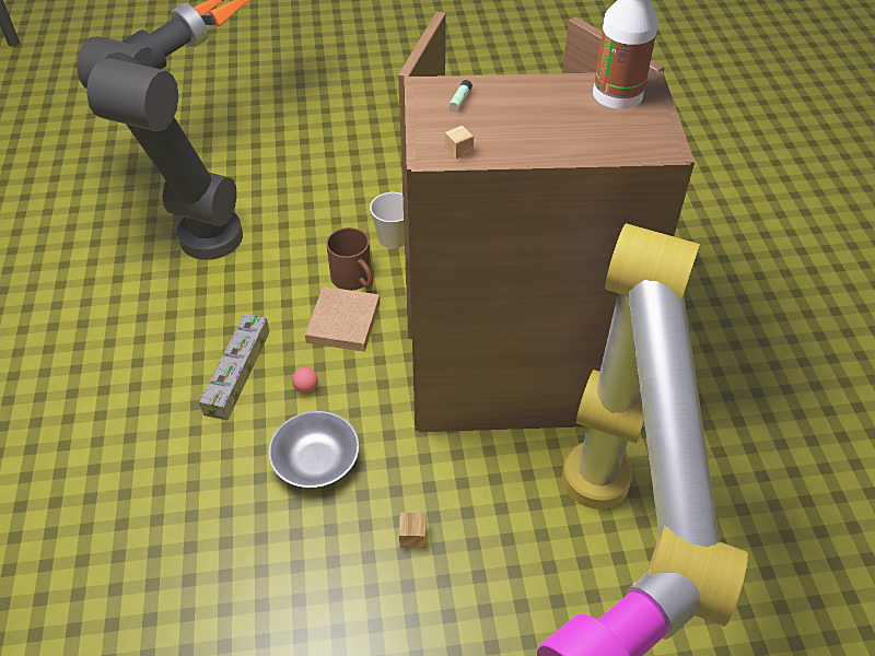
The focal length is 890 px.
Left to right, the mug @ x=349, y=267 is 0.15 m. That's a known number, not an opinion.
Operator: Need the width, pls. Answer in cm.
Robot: 15 cm
